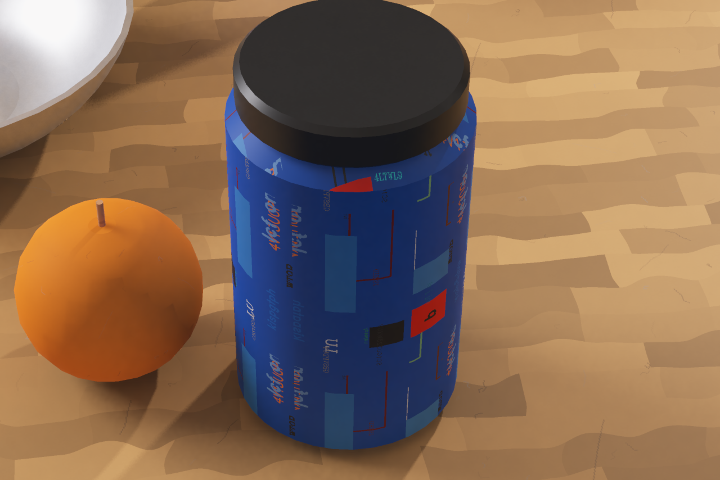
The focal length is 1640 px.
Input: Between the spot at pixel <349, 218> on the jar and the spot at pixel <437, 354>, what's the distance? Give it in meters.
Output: 0.079
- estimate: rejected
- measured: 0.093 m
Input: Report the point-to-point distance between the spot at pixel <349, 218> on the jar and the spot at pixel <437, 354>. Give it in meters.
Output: 0.093
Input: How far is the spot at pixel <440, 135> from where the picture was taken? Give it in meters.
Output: 0.575
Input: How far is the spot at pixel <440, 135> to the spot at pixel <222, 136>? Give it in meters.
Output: 0.264
